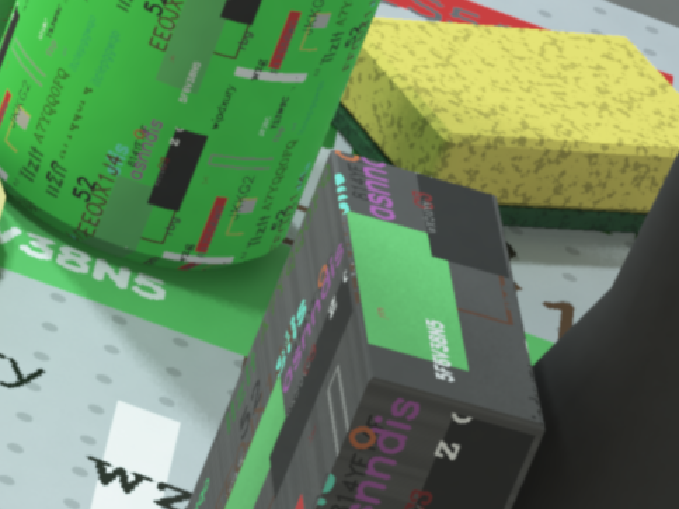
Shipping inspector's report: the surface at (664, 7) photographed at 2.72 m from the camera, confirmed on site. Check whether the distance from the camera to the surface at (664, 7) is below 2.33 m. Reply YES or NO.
NO
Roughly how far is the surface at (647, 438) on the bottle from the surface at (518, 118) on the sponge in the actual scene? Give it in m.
0.6
